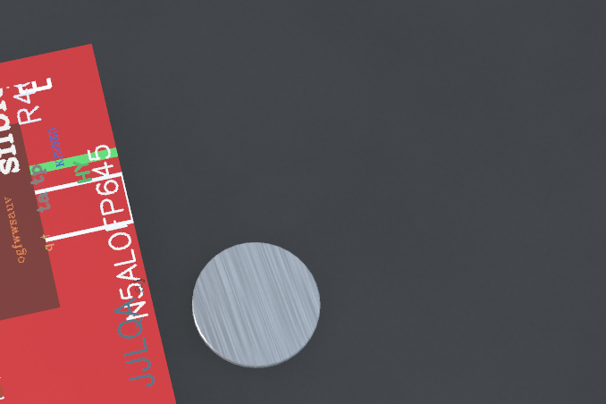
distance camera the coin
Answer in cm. I'd say 31.6 cm.
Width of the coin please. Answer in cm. 2.6 cm wide.
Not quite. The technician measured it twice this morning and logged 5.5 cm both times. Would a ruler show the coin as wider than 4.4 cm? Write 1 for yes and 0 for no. 1
